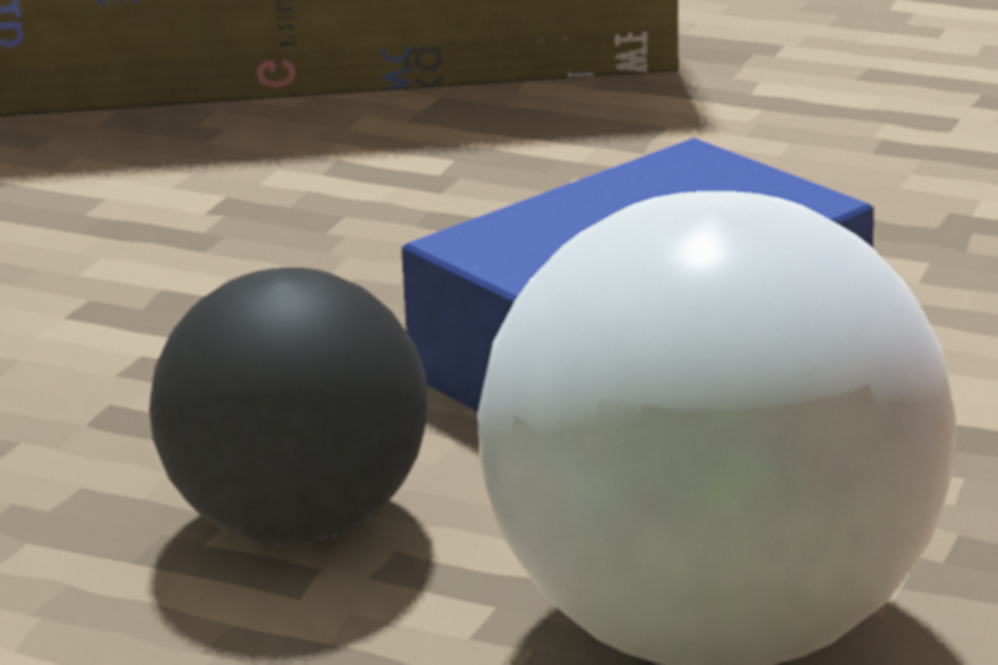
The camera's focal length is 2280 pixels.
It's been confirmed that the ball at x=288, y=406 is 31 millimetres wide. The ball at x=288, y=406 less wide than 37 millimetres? yes
